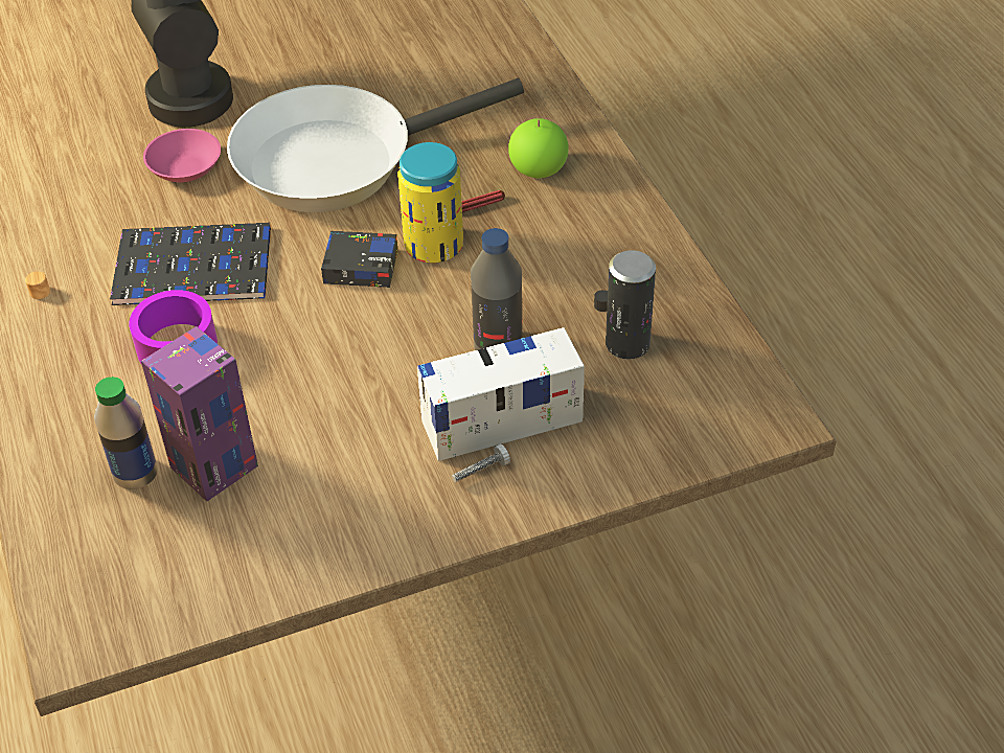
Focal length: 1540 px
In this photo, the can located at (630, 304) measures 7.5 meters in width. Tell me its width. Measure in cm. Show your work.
7.5 meters can't be right, so I'll go by the picture.
Distance from the camera: about 176.3 cm
Edges: (608, 303), (652, 306)
Size in the image = sqrt((652 - 608)^2 + (306 - 303)^2) = 44 px
Physical size = distance from the camera * size in the image / focal length = 176.3 * 44 / 1540 = 5.0 cm
